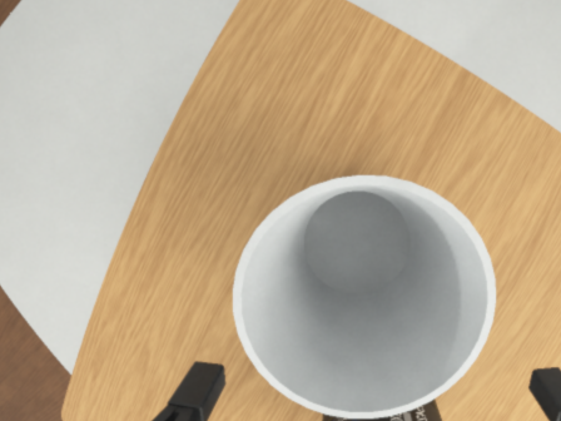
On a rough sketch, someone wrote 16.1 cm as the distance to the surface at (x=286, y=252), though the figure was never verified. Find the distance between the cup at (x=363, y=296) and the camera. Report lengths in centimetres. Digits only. 23.4
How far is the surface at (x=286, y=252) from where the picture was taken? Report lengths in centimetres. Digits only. 20.1
